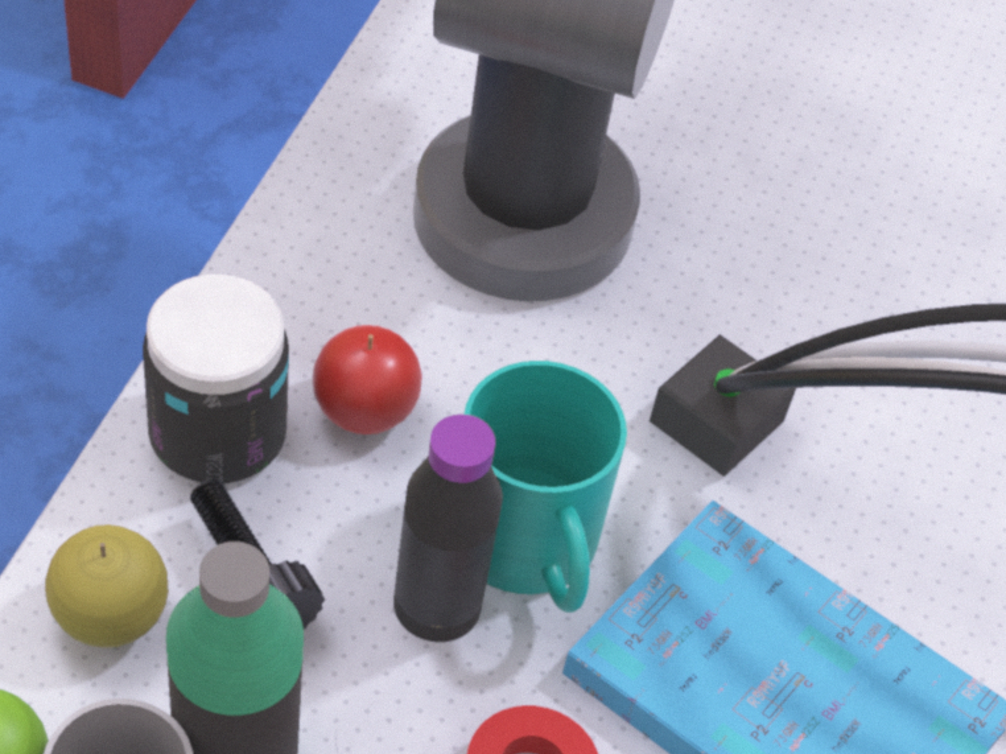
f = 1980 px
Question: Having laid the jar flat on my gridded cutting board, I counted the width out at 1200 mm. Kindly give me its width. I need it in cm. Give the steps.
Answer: 1200 mm can't be right, so I'll go by the picture.
Distance from the camera ≈ 103.0 cm
Endpoints: (144, 378), (287, 378)
Size in pixels = 287 − 144 = 143 px
True size = distance from the camera × size in pixels / focal length = 103.0 × 143 / 1980 = 7.4 cm
